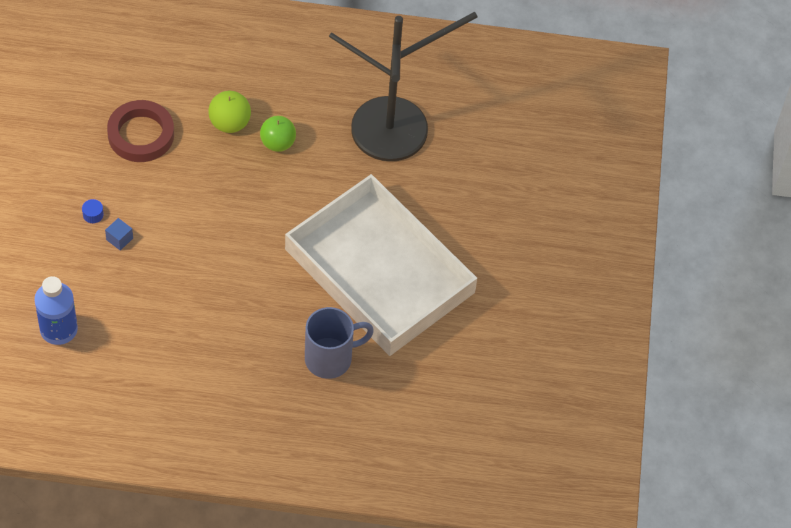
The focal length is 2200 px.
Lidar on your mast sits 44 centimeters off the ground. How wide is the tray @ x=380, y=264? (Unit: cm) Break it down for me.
Distance from the camera ≈ 361.5 cm
Opposite edges: (325, 206), (436, 320)
Size in pixels = √((436 - 325)² + (320 - 206)²) = 159 px
Physical size = distance from the camera × size in pixels / focal length = 361.5 × 159 / 2200 = 26.1 cm
